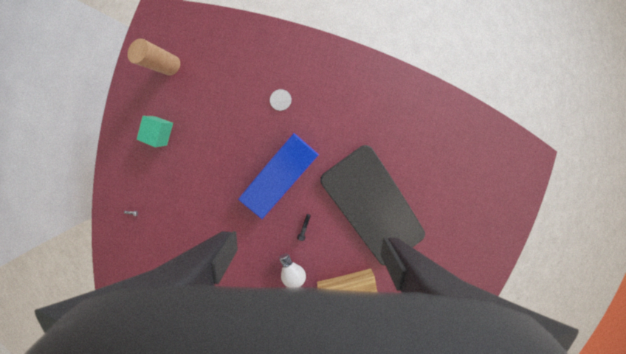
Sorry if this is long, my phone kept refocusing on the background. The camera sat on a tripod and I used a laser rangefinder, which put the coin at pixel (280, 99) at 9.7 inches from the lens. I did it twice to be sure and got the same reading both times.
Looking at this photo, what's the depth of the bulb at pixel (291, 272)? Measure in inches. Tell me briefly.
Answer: It's 10.1 inches away.
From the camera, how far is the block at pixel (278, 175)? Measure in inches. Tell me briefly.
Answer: 9.6 inches from the camera.
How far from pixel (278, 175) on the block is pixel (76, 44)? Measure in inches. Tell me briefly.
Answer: Straight line: 17.1 inches.
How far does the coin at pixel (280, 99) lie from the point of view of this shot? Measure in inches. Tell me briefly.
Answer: 9.7 inches from the camera.
